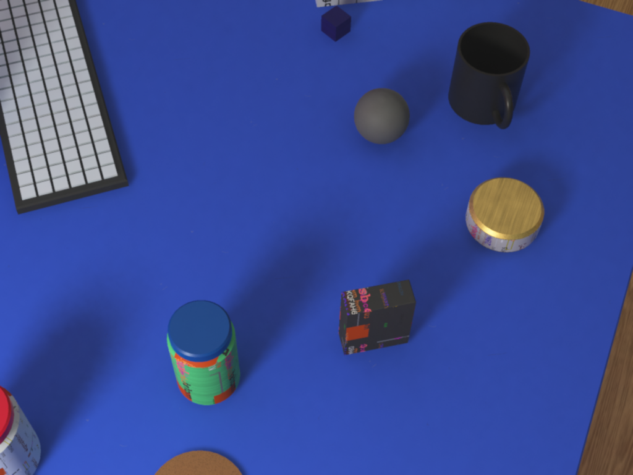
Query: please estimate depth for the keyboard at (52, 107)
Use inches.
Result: Seen from the camera, the keyboard at (52, 107) lies at a depth of 48.2 inches.
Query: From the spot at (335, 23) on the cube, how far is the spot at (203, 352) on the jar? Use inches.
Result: A string stretched from the spot at (335, 23) on the cube to the spot at (203, 352) on the jar would measure 20.9 inches.
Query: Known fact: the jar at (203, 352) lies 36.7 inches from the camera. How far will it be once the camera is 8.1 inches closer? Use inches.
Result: Going by the figure you gave, it's 28.6 inches.
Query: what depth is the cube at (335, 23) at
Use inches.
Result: The range from the camera to the cube at (335, 23) is 50.1 inches.
